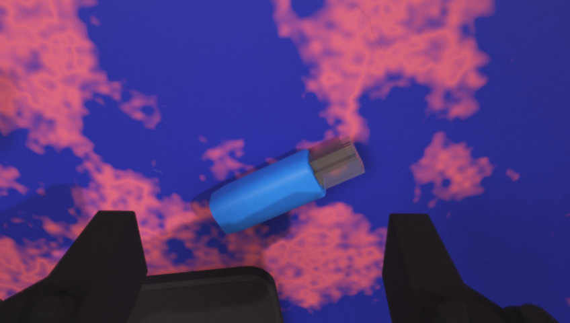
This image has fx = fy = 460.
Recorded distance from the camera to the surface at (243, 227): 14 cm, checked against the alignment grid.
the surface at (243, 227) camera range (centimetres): 14
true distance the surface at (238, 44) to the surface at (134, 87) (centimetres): 3
